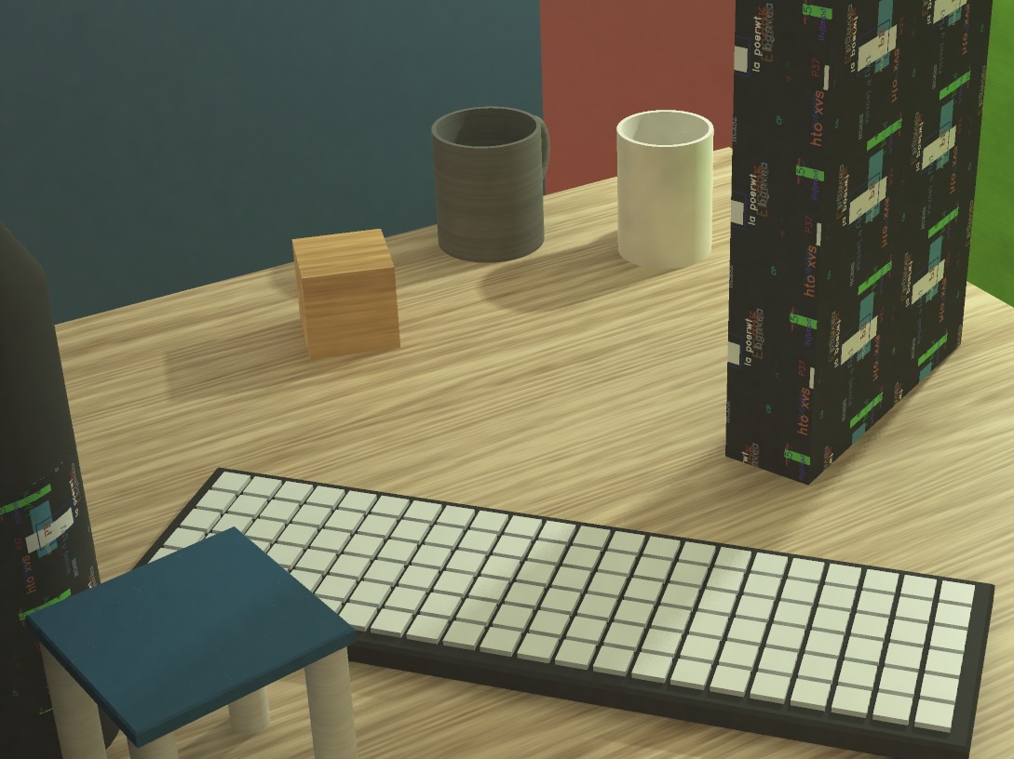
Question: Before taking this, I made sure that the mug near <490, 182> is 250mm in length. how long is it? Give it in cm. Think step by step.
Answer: Real size ≈ 25.0 cm (given)
No estimate is needed, so the answer is 25.0 cm.
